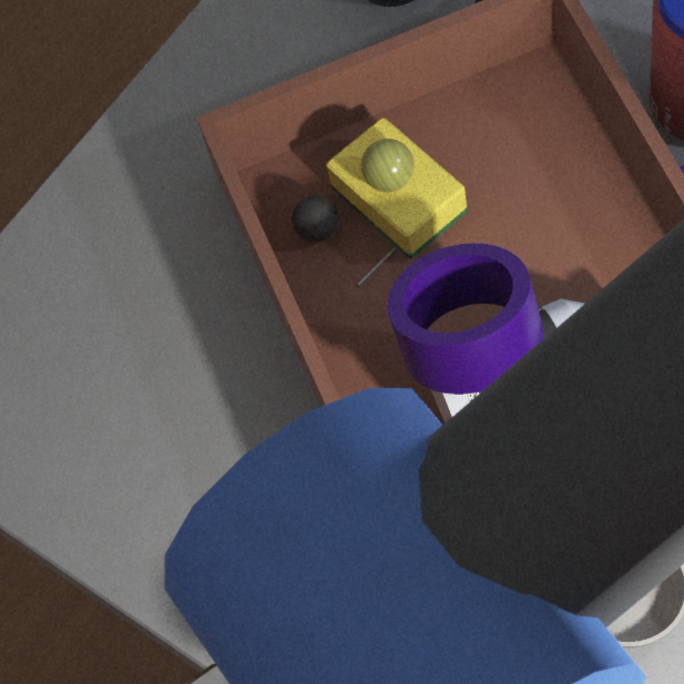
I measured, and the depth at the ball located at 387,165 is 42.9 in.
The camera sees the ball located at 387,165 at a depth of 42.9 in.
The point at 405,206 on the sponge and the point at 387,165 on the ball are 1.2 in apart.
